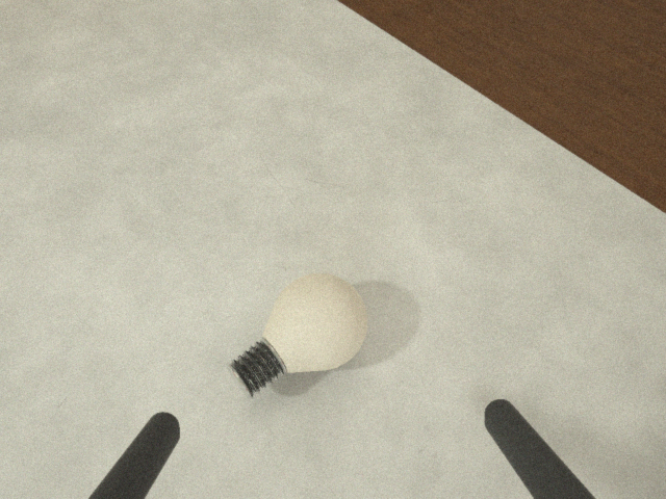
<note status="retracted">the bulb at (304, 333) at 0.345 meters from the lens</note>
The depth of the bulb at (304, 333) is 0.255 meters.
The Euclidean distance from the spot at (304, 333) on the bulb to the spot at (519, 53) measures 1.95 meters.
